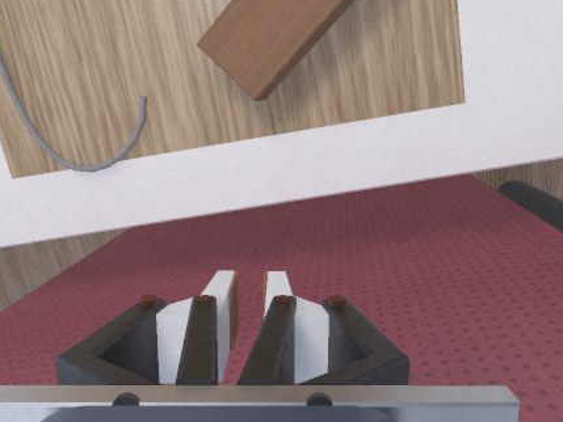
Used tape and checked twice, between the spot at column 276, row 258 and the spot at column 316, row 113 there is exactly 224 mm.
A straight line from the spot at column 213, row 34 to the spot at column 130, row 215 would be 169 mm long.
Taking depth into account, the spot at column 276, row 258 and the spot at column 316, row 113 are 224 mm apart.
